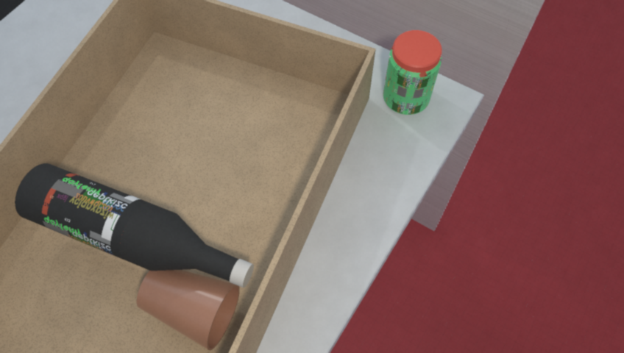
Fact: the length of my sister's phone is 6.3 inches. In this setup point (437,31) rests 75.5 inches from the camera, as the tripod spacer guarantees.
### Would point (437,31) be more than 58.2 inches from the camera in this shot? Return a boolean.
true

